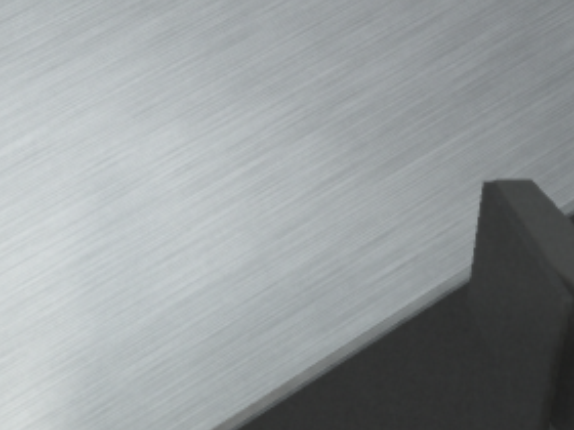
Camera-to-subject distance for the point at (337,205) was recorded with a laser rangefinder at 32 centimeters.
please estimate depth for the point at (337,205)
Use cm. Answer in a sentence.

The stated value is 32 centimetres.

